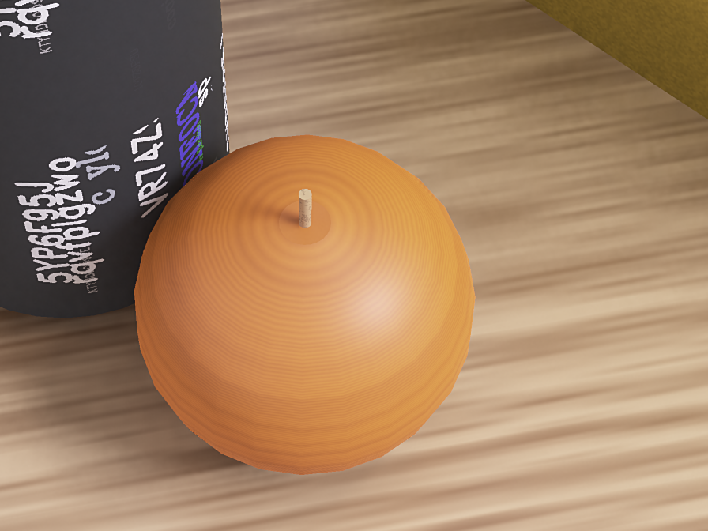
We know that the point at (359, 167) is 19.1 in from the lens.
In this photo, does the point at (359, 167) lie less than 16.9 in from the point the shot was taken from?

no

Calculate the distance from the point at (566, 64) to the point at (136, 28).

about 7.8 in

